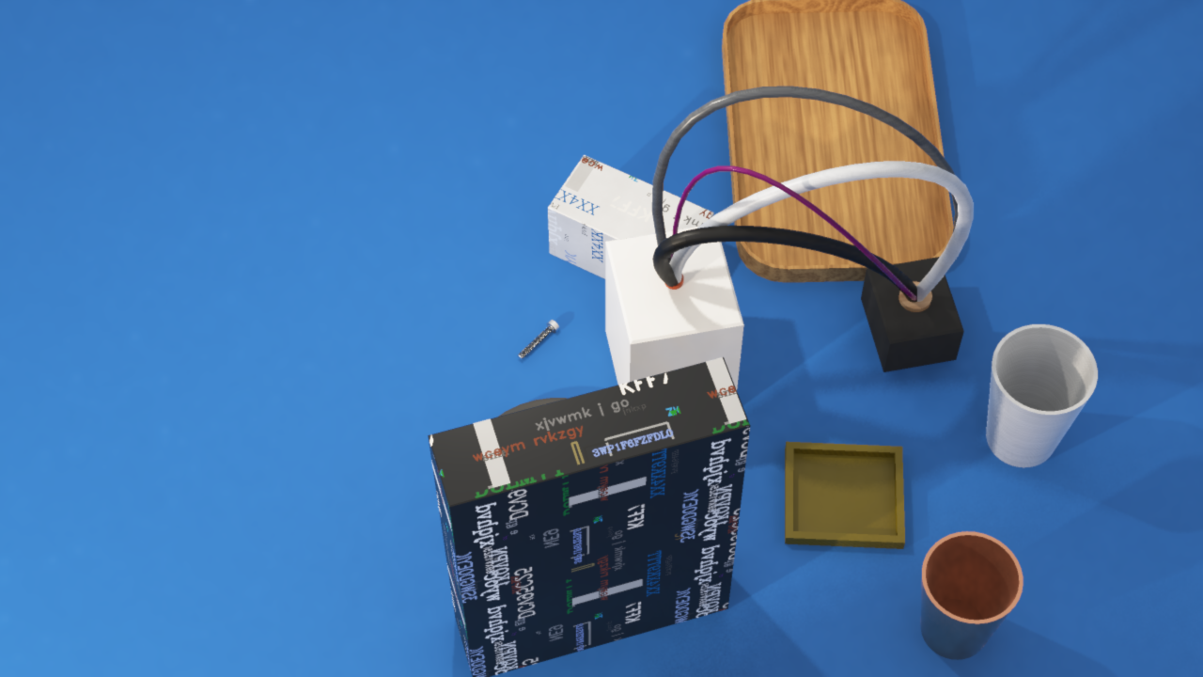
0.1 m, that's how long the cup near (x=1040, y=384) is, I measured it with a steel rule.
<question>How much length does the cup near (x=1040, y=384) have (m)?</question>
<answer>0.1</answer>
